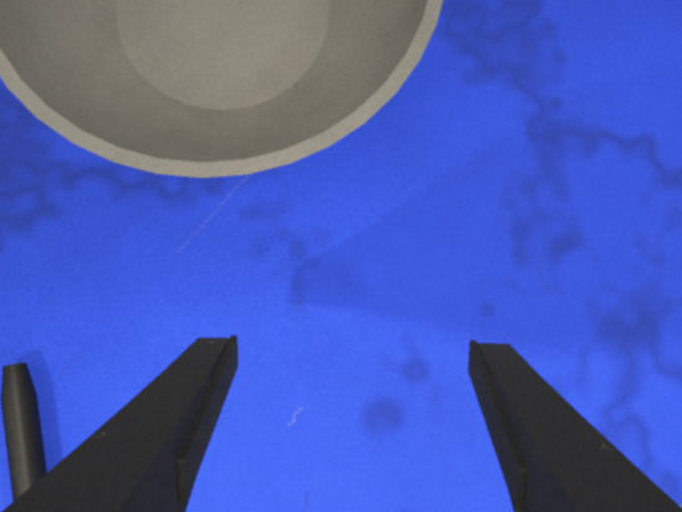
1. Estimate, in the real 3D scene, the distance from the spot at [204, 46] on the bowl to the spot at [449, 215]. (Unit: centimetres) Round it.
7
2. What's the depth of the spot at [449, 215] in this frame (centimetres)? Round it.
17
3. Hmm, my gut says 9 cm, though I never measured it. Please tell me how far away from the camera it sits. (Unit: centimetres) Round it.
17
